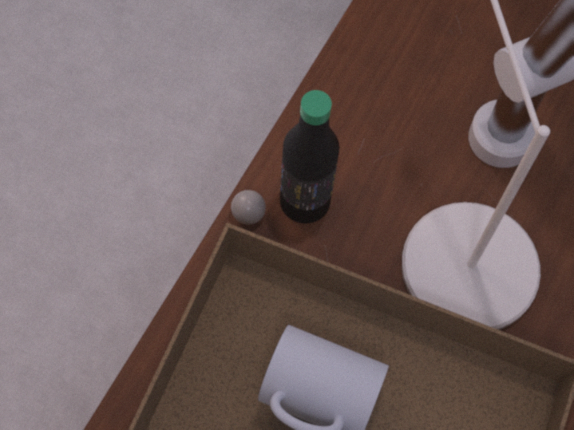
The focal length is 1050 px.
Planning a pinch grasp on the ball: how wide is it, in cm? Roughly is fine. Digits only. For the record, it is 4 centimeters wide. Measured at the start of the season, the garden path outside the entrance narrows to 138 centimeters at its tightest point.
4
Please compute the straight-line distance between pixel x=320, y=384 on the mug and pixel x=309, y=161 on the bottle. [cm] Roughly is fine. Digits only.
24
